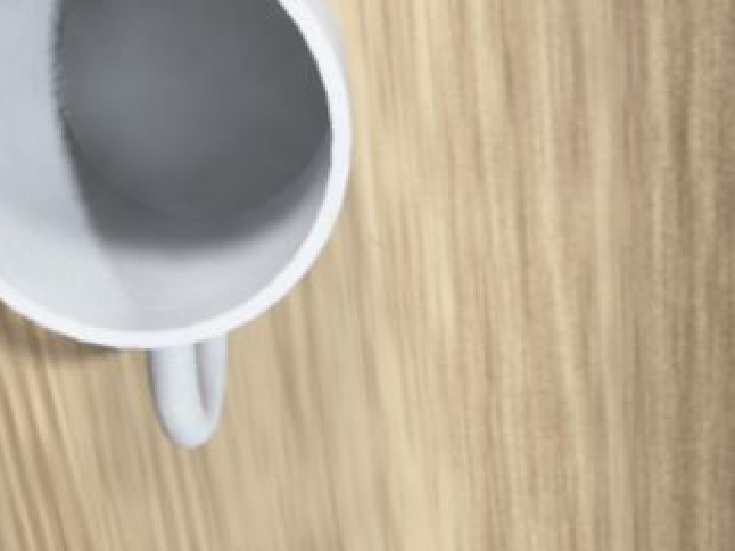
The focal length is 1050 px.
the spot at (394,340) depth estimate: 293 millimetres
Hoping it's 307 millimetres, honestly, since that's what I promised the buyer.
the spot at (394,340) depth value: 293 millimetres
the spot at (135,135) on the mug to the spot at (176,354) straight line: 86 millimetres
